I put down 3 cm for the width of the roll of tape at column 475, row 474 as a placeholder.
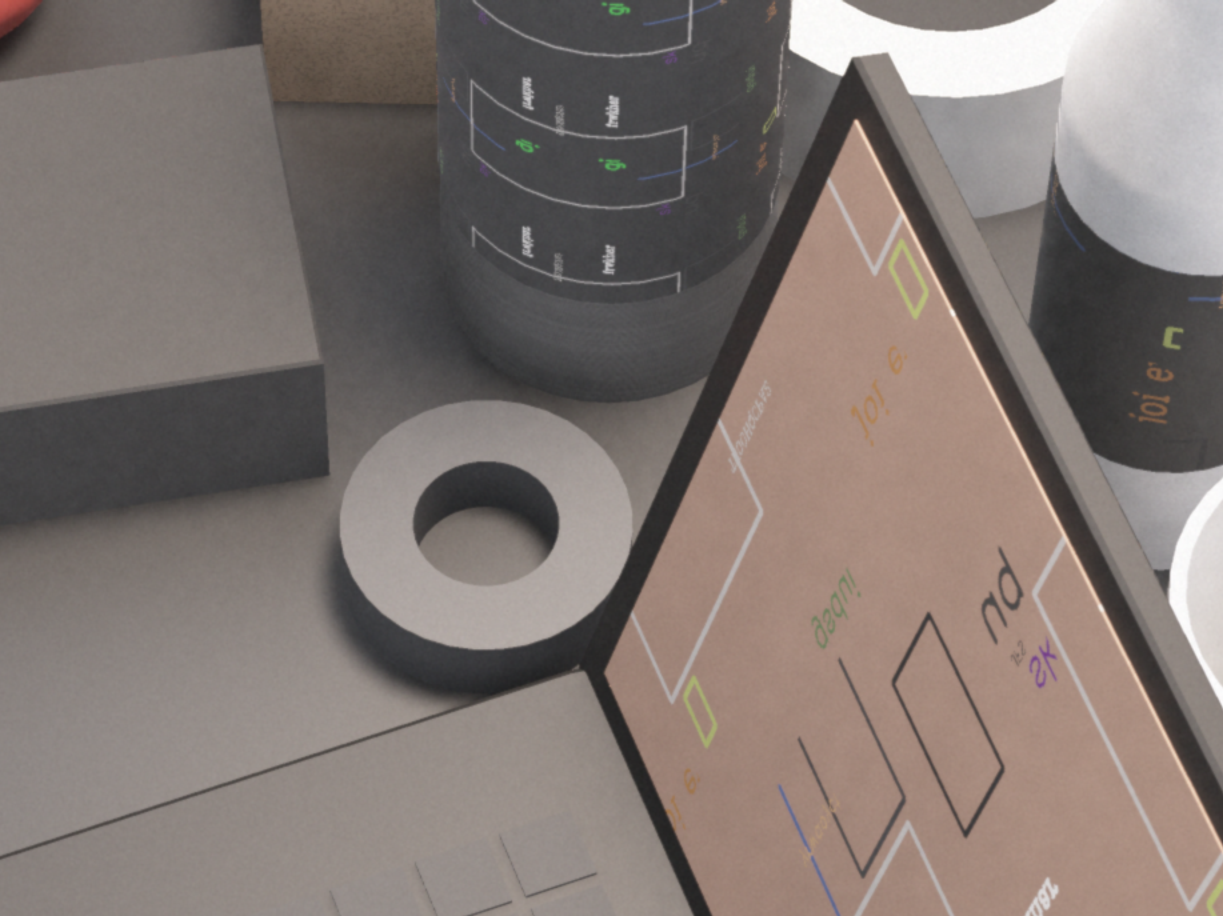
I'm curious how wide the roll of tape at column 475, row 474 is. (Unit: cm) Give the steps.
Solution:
Depth ≈ 120.7 cm
Endpoints: (349, 485), (607, 600)
Size in the image = √((607 − 349)² + (600 − 485)²) = 282 px
Focal length ≈ 5560 px
Actual size = depth × size in the image ÷ focal length = 120.7 × 282 ÷ 5560 = 6.1 cm
